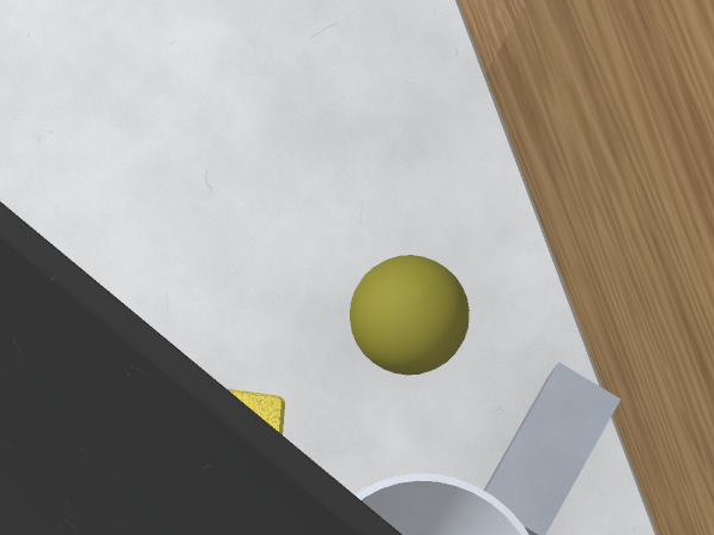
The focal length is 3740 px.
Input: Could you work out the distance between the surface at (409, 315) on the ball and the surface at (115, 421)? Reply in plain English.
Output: Approximately 45.1 centimetres.
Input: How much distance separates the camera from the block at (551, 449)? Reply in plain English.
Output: Roughly 152.5 centimetres.
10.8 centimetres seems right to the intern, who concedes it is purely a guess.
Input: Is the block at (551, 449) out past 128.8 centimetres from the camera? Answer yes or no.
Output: yes
